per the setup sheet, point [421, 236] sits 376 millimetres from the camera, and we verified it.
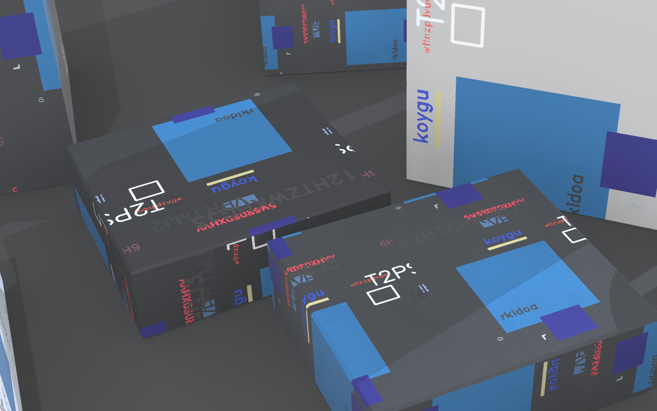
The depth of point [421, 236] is 376 millimetres.
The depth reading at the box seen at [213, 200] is 400 millimetres.
